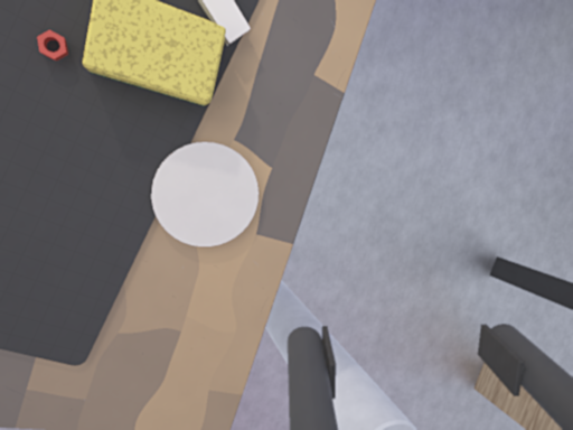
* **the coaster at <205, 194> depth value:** 0.322 m
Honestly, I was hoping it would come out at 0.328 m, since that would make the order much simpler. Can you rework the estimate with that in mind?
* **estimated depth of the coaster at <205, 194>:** 0.322 m
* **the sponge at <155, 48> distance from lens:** 0.267 m
